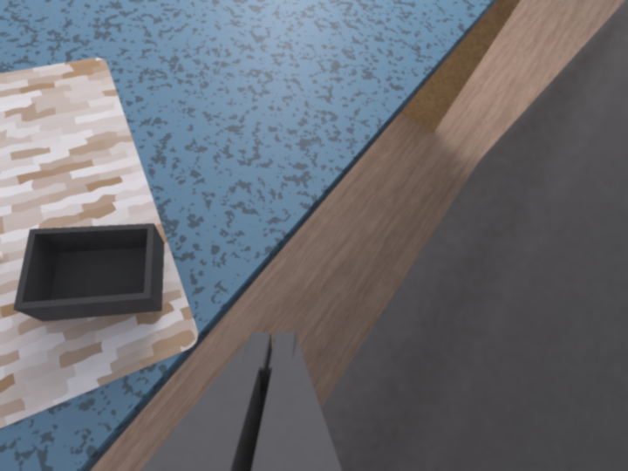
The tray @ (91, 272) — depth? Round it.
36 cm
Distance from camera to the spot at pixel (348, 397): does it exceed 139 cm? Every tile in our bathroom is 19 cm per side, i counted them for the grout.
no
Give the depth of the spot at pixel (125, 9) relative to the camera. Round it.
53 cm
